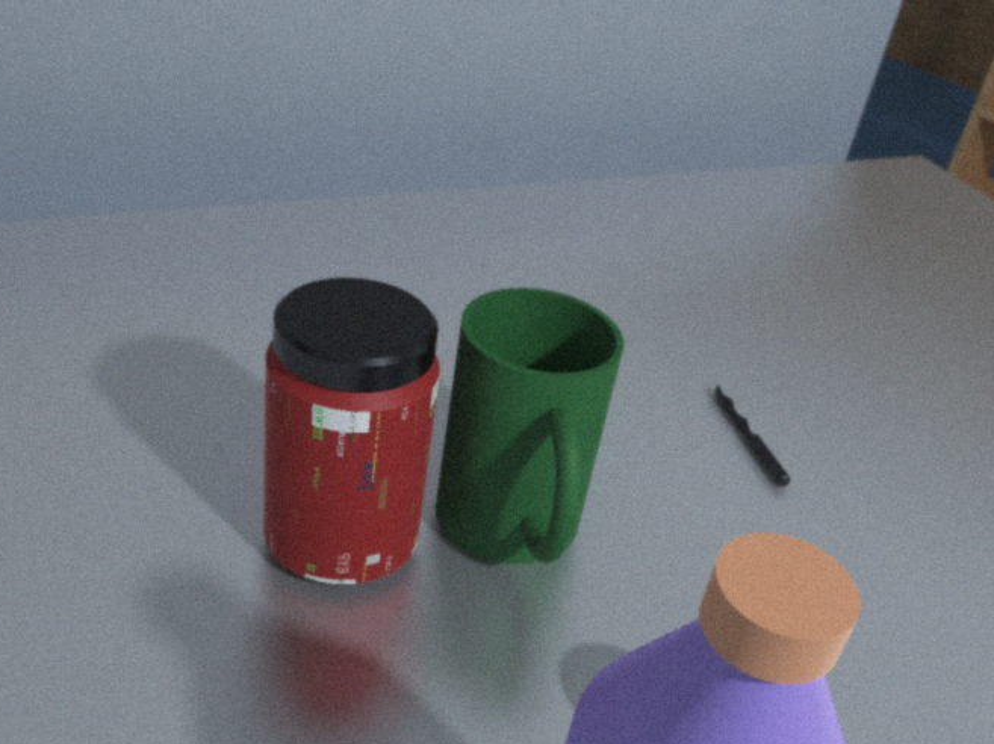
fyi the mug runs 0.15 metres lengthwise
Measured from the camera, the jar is 0.48 metres away.
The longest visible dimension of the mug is 0.15 metres.
